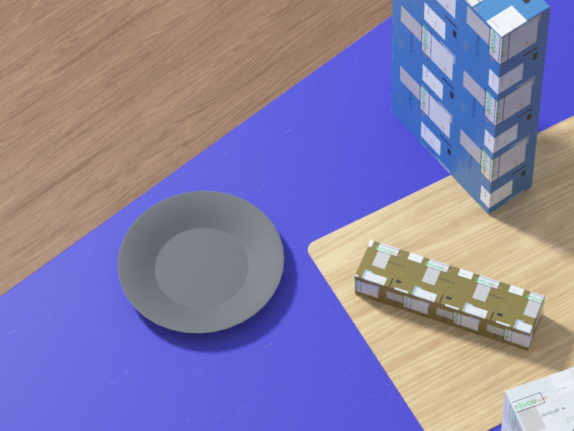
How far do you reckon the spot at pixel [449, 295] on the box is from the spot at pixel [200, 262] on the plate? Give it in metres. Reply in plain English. Estimated: 0.27 meters.
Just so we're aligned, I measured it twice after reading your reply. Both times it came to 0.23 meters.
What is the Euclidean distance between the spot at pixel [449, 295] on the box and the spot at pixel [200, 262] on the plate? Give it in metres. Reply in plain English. The stated value is 0.23 meters.
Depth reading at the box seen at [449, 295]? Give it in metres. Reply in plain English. Depth: 1.9 meters.
